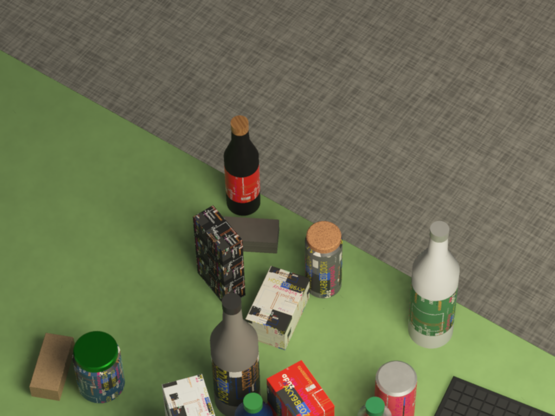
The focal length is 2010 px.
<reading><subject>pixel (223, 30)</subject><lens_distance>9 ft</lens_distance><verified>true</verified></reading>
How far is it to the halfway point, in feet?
4.5 ft
